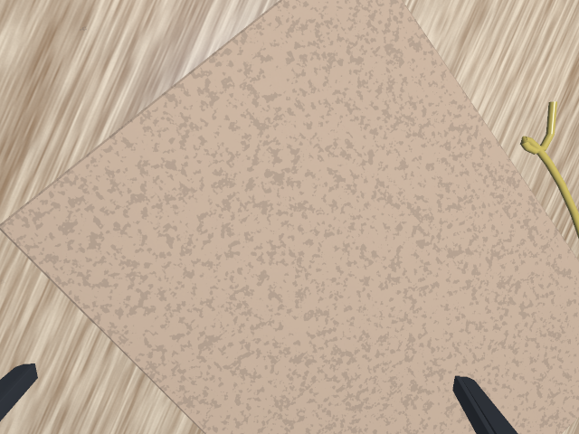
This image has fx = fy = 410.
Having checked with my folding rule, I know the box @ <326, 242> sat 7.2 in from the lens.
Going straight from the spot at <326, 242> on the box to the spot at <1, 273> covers 7 in.
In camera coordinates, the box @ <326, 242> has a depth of 7.2 in.
